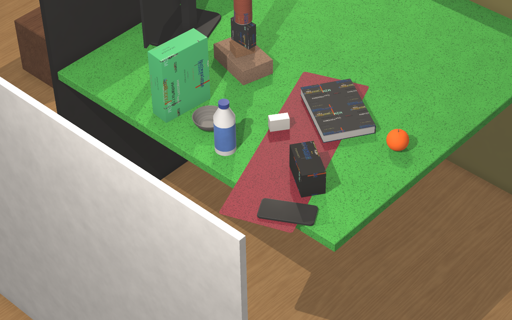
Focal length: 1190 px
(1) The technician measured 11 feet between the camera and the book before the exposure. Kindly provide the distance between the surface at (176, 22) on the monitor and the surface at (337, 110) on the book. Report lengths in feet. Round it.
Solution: 2 feet
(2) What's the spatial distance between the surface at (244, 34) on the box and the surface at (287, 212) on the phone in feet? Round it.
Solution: 2 feet
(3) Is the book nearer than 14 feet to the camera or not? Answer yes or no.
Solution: yes
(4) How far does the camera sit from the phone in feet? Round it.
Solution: 10 feet
